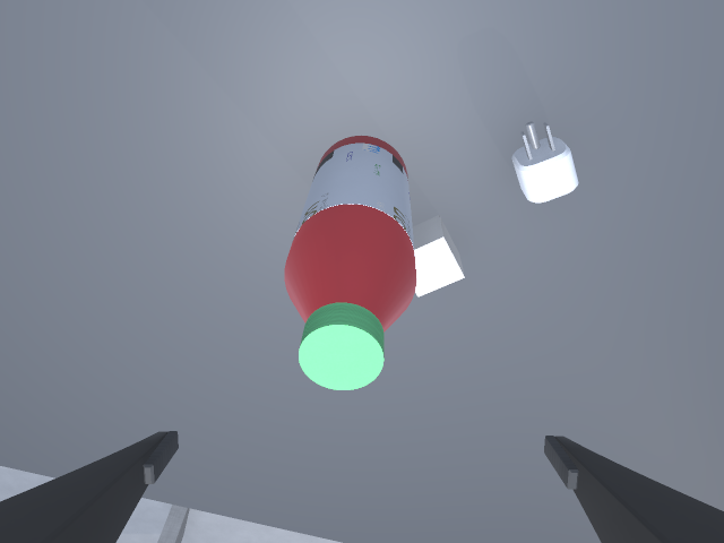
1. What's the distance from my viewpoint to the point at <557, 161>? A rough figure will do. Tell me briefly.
Maybe 28 centimetres.
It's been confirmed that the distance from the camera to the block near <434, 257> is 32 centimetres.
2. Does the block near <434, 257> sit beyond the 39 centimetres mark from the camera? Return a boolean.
False
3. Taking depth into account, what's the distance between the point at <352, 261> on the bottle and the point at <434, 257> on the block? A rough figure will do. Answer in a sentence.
I get 13 centimetres.
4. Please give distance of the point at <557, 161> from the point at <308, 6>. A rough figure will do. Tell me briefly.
16 centimetres
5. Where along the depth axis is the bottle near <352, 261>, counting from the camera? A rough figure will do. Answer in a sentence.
The depth is 20 centimetres.
